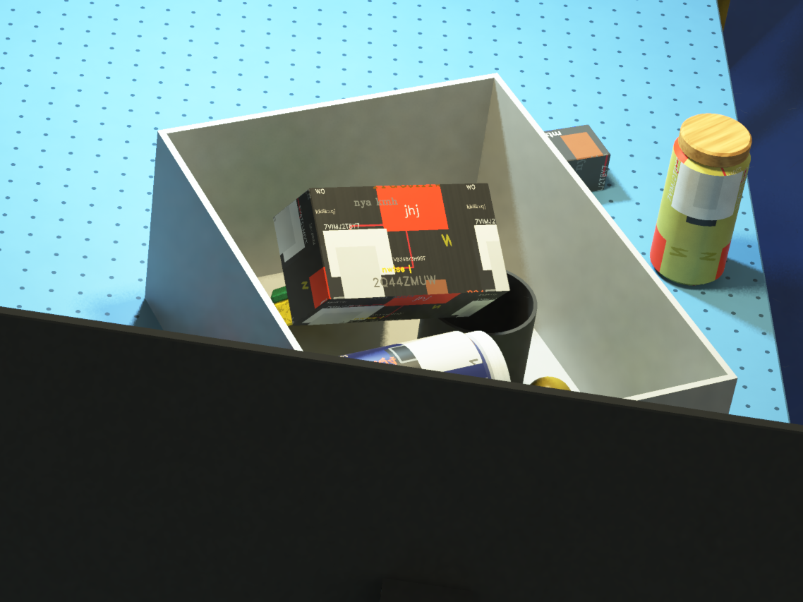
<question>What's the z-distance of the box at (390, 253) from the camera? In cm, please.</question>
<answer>209</answer>
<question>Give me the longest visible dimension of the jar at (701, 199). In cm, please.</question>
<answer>15</answer>
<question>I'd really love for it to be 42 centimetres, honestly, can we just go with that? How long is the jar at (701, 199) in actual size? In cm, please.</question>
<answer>15</answer>
